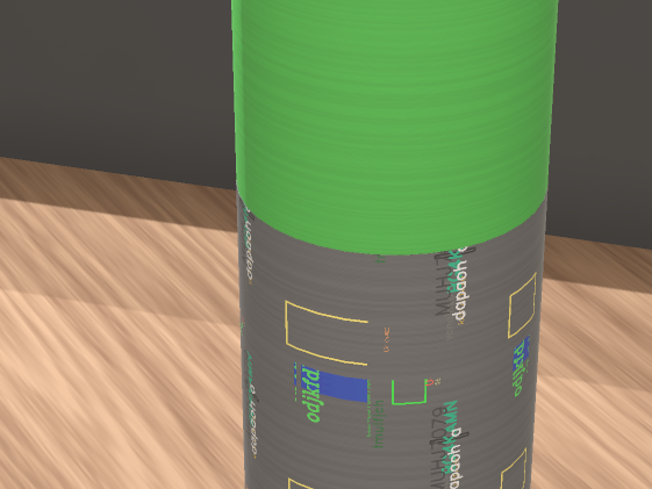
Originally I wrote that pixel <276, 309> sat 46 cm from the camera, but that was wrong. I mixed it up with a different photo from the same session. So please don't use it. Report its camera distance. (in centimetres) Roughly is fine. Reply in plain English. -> It's about 59 cm away.
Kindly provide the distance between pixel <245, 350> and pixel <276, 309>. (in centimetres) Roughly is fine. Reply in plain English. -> Roughly 3 cm in a straight line.
